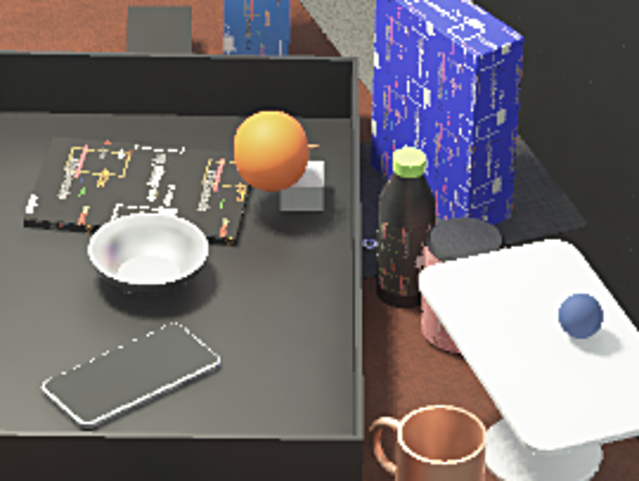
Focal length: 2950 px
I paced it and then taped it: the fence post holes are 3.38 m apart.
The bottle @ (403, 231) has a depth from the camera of 2.75 m.
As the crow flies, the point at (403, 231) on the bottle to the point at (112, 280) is 0.28 m.
